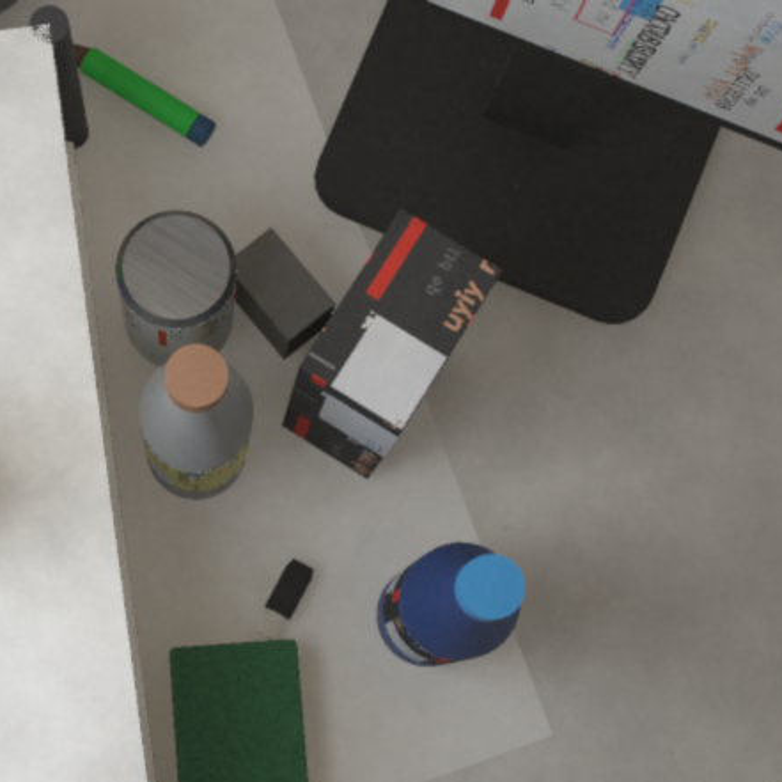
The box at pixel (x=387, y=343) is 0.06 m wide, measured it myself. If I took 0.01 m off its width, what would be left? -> That comes to 0.05 m.
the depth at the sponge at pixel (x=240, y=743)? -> The depth is 0.99 m.
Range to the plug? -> The depth is 1.02 m.
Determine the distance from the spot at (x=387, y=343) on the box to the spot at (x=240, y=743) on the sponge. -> It comes to 0.26 m.
